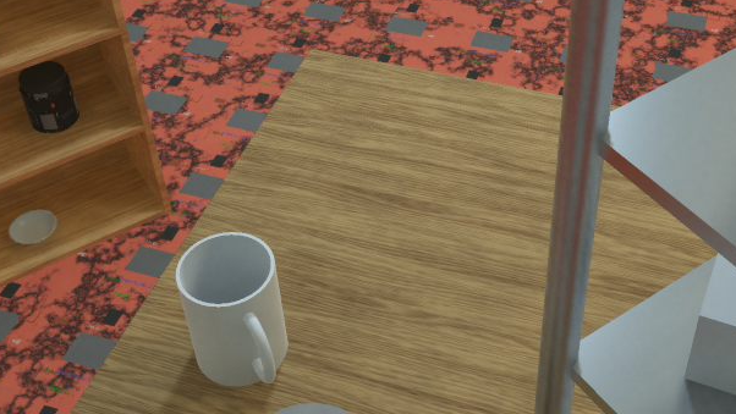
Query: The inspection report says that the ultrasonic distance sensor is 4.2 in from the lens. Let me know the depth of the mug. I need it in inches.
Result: 34
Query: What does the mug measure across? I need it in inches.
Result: 3
